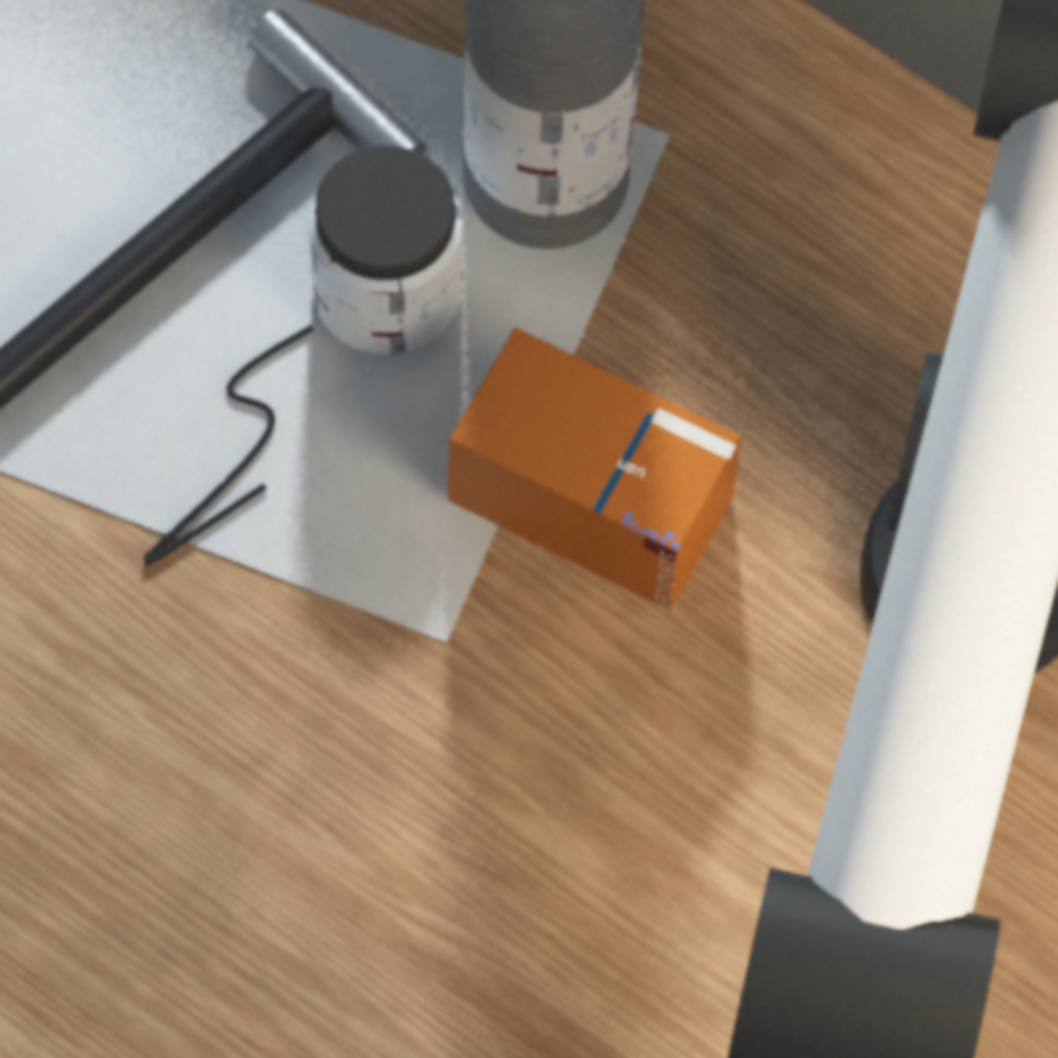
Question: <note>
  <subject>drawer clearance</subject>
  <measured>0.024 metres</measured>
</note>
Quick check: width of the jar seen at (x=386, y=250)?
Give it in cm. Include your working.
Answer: Depth ≈ 255.7 cm
Edge pixels: (311, 249), (461, 249)
Size in the image = 461 − 311 = 150 px
Focal length ≈ 5050 px
Physical size = depth × size in the image ÷ focal length = 255.7 × 150 ÷ 5050 = 7.6 cm
